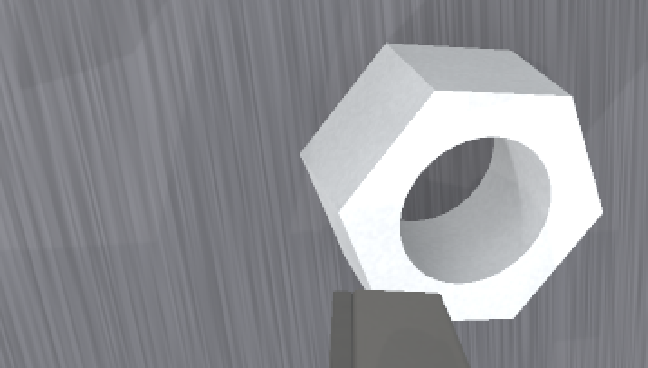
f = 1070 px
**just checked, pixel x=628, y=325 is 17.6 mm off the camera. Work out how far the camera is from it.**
17.6 mm can't be right. It looks like about 17.6 cm.

